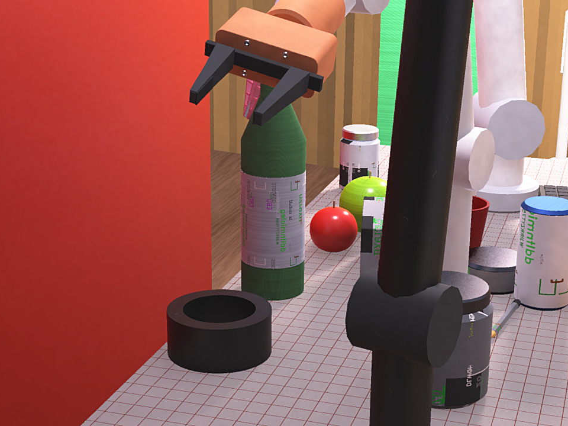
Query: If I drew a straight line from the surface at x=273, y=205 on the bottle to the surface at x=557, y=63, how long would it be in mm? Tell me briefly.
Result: 2972 millimeters
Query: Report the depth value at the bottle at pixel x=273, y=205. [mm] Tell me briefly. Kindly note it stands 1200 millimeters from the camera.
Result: 1200 millimeters from the camera.
